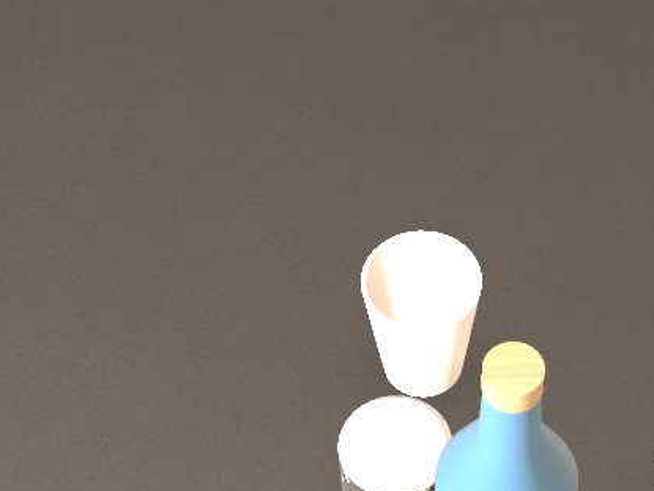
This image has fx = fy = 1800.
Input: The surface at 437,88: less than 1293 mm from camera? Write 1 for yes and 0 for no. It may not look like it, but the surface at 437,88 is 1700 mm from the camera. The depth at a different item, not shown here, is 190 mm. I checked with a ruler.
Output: 0
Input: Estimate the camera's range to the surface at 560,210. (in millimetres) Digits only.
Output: 1614
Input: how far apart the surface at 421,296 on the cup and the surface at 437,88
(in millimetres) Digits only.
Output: 271
